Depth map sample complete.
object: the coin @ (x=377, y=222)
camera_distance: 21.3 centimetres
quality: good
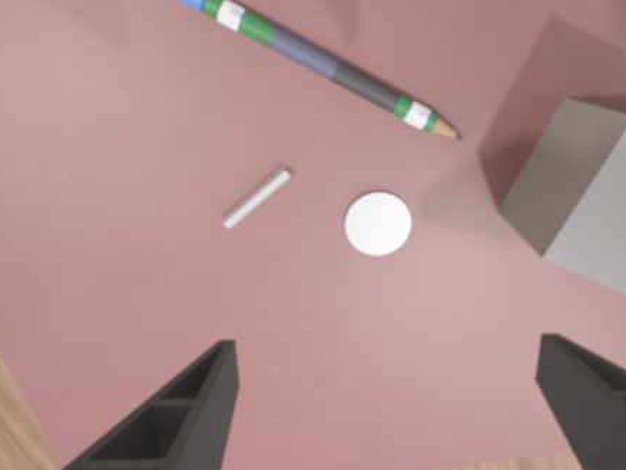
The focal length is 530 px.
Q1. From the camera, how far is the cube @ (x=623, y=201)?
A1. 16.1 centimetres

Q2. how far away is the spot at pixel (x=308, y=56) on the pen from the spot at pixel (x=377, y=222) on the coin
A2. 6.8 centimetres

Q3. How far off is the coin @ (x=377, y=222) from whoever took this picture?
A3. 21.3 centimetres

